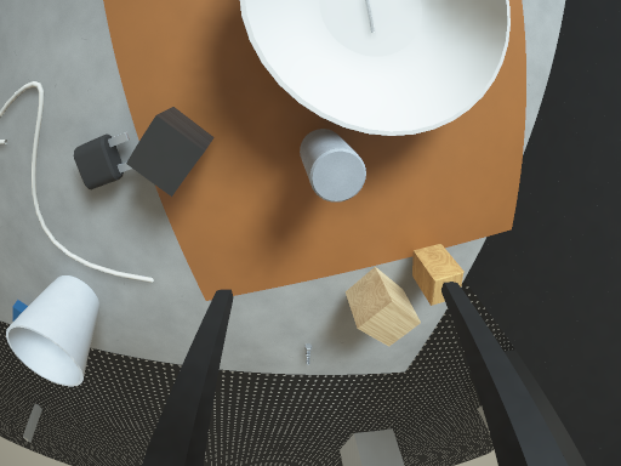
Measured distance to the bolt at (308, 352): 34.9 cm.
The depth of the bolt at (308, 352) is 34.9 cm.
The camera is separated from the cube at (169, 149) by 17.9 cm.
